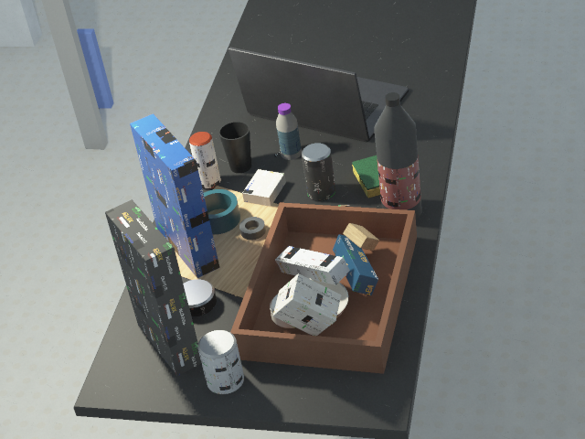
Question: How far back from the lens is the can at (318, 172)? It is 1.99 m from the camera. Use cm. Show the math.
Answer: Distance = 199.0 cm (your figure)
There's nothing to calculate: the depth is 199.0 cm.
